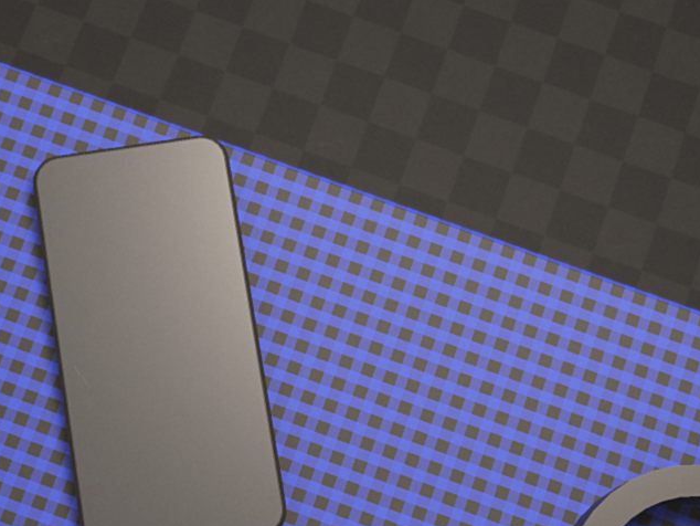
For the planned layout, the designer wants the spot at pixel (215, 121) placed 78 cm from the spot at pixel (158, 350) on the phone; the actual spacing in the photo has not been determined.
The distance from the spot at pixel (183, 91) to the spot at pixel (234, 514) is 104.8 cm.
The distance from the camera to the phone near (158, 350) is 64.5 cm.
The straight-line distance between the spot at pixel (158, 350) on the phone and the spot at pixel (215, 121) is 100.8 cm.
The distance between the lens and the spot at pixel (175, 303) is 65 cm.
